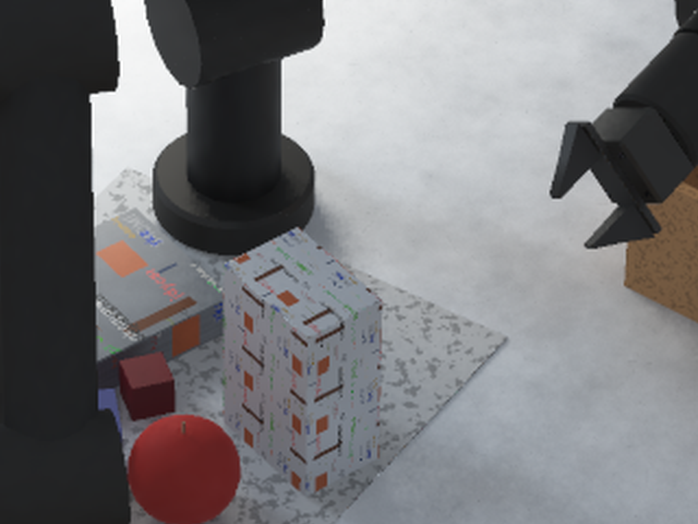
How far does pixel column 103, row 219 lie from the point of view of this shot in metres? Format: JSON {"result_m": 3.9}
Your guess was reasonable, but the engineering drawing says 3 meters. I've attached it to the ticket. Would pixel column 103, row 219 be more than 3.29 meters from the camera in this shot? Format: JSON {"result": false}
